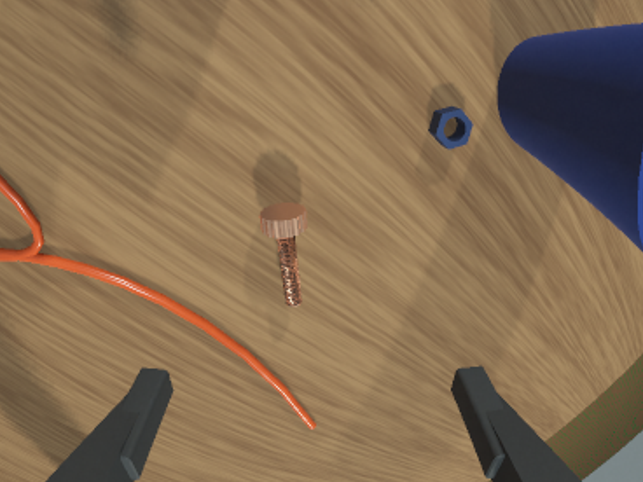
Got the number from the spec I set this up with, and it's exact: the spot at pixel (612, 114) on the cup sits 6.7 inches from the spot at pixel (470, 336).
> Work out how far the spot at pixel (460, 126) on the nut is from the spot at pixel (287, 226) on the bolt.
Measured point to point, the spot at pixel (460, 126) on the nut and the spot at pixel (287, 226) on the bolt are 3.4 inches apart.
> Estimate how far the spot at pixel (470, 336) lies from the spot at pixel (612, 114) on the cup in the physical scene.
The Euclidean distance from the spot at pixel (612, 114) on the cup to the spot at pixel (470, 336) measures 6.7 inches.
